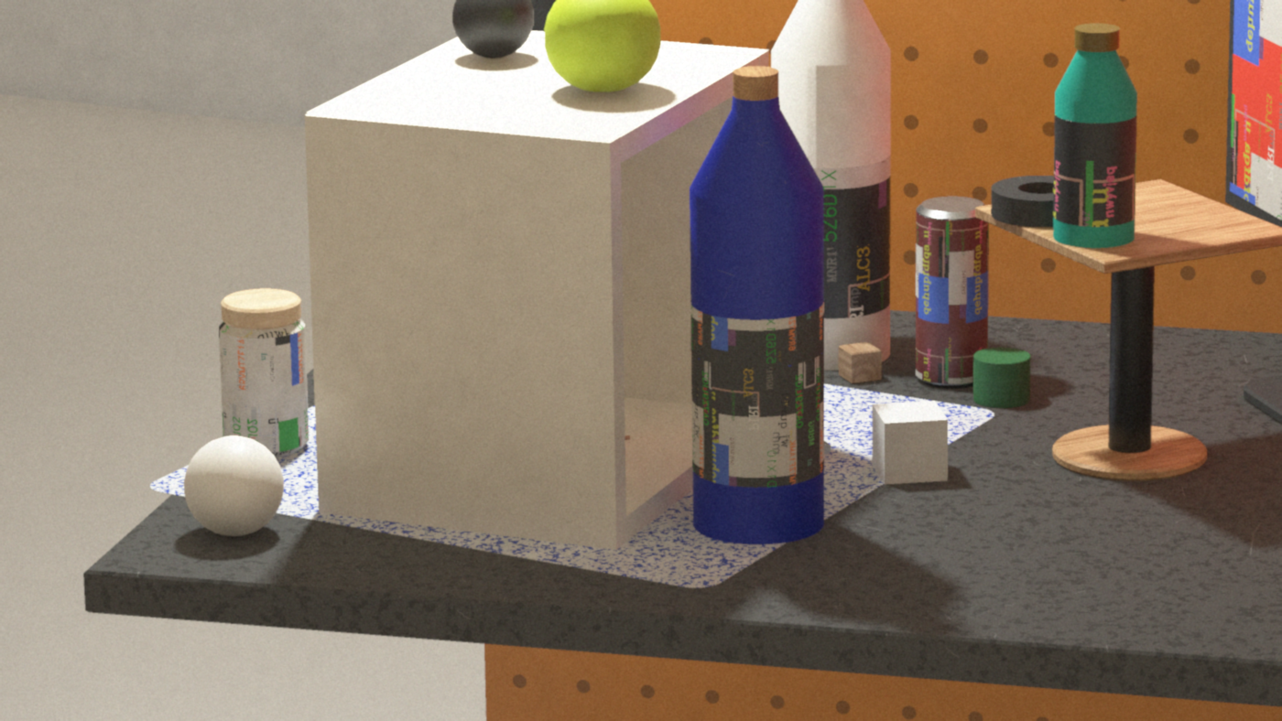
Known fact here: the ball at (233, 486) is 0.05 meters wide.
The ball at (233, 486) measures 0.05 meters across.
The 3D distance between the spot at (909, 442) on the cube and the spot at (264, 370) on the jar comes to 0.35 meters.
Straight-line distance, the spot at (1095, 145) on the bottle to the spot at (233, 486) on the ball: 0.47 meters.
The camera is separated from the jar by 2.48 meters.
